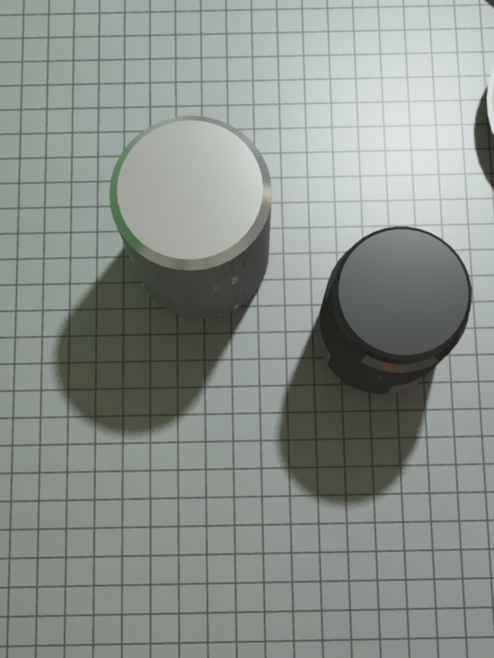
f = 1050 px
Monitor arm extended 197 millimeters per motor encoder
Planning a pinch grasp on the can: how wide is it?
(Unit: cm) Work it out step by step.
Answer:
Depth: about 47.5 cm
Edges: (112, 213), (270, 220)
Apparent size = sqrt((270 - 112)^2 + (220 - 213)^2) = 158 px
True size = depth * apparent size / focal length = 47.5 * 158 / 1050 = 7.1 cm
